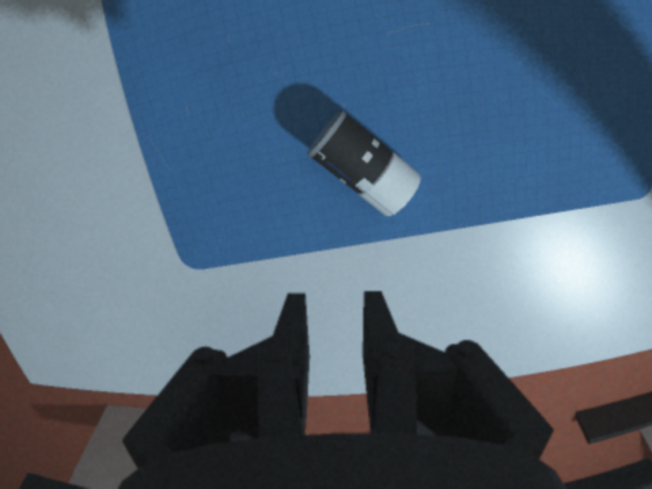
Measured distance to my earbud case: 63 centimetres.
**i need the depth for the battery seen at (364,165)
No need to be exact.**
22 centimetres.

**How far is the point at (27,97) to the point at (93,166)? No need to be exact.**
8 centimetres.

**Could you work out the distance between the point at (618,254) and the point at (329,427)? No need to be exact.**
172 centimetres.

